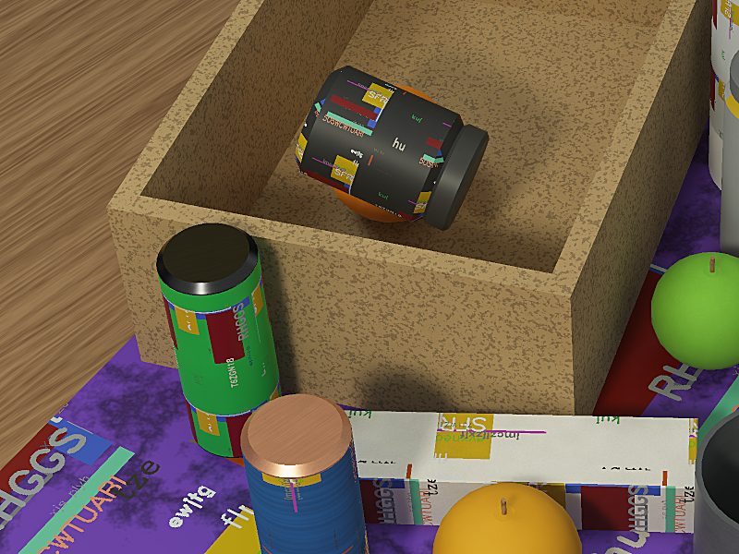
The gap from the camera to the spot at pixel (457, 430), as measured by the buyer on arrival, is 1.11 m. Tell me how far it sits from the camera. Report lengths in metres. 1.11 m.
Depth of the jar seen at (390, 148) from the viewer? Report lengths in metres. 1.15 m.
